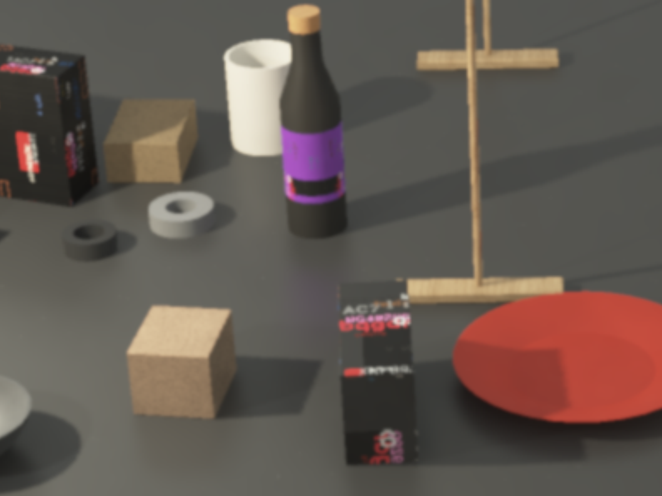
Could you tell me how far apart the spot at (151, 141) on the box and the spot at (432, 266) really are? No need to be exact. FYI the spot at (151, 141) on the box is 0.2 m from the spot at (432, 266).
0.2 m.

